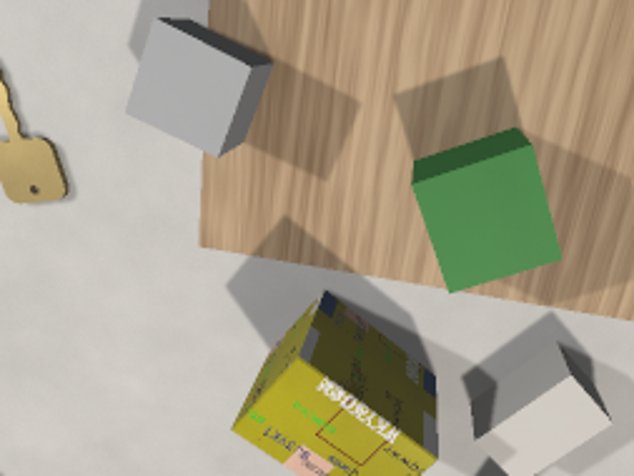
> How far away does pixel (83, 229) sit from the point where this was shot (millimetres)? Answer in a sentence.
The depth is 309 millimeters.
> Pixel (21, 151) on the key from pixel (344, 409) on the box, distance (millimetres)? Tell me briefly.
Straight line: 180 millimeters.
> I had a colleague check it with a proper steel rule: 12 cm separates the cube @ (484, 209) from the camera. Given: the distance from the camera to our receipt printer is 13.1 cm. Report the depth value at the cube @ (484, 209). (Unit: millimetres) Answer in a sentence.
It's 120 millimeters away.
